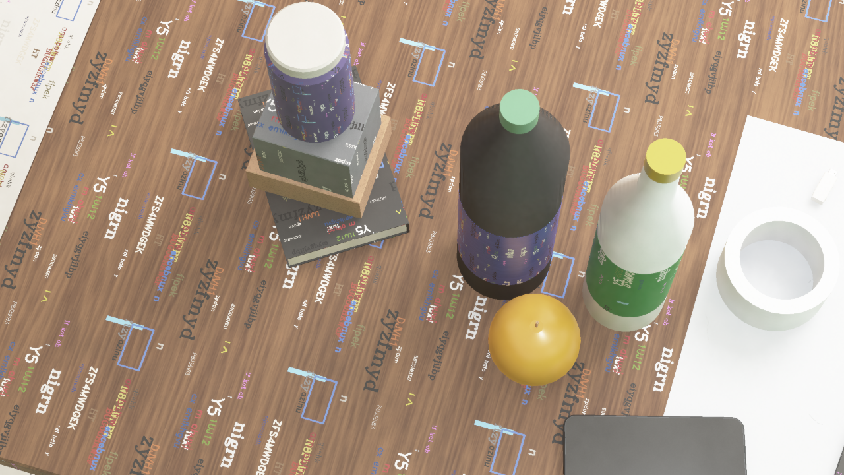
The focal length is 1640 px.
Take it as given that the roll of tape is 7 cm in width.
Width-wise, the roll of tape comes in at 7 cm.
